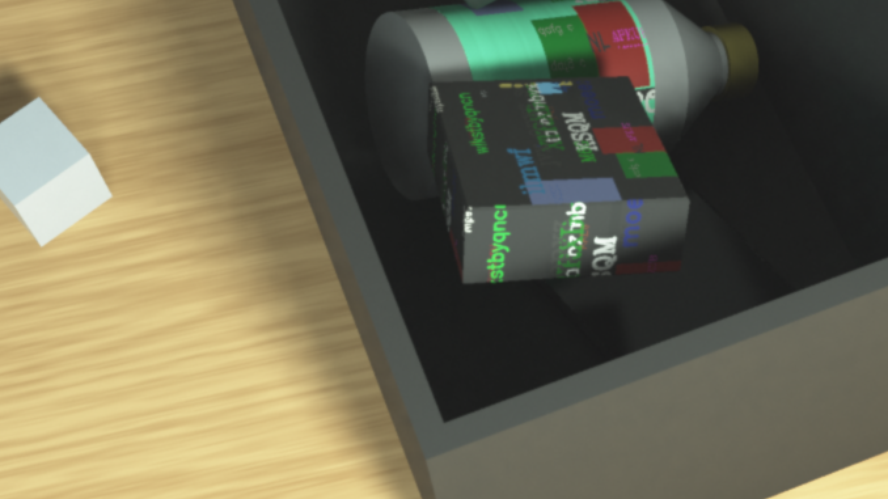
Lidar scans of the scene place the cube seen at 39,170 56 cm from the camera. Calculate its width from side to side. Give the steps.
Depth = 56.0 cm (as stated)
Endpoints: (1, 198), (79, 143)
Span in pixels = √((79 - 1)² + (198 - 143)²) = 95 px
Focal length ≈ 1660 px
Actual span = depth × span in pixels / focal length = 56.0 × 95 / 1660 = 3.2 cm
